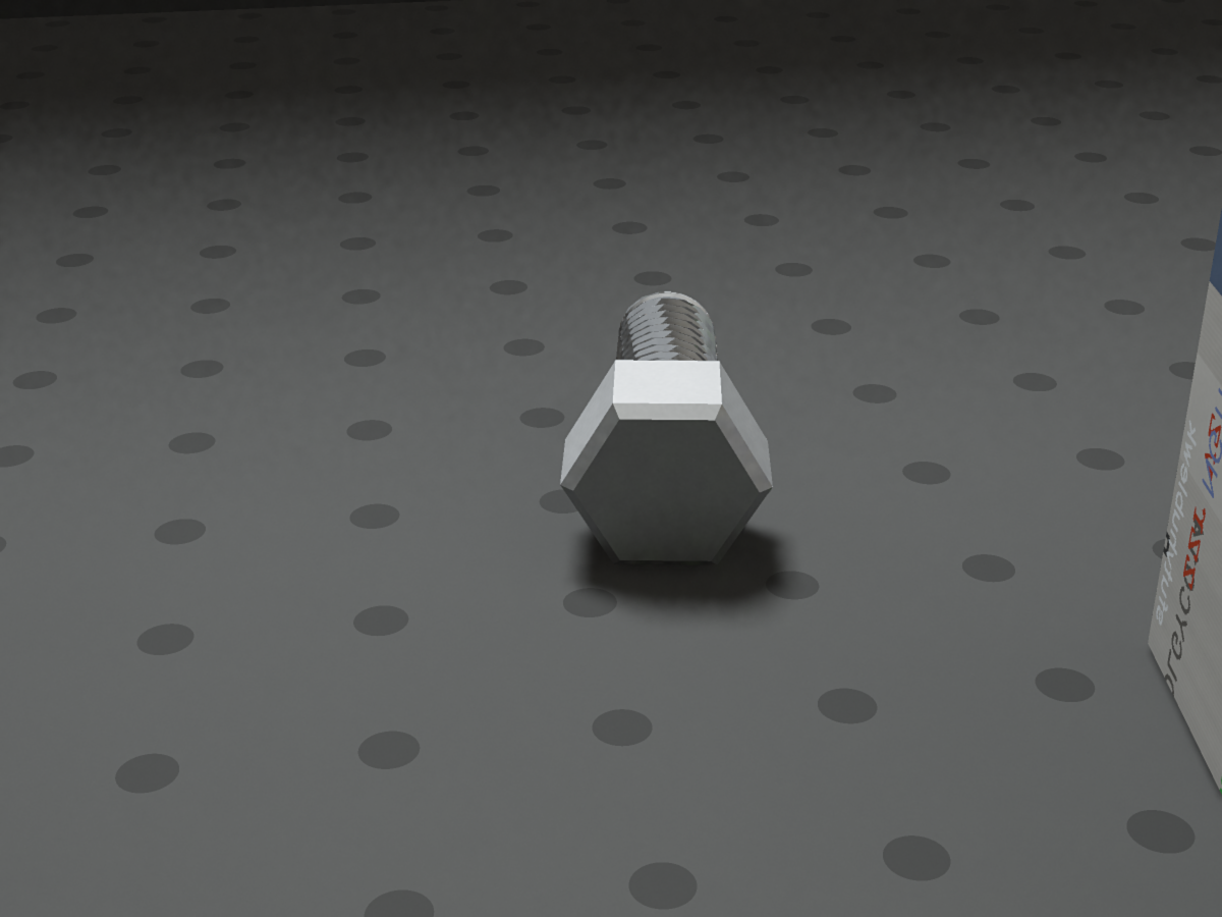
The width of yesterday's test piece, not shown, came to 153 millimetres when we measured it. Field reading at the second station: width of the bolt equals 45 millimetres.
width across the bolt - 45 millimetres
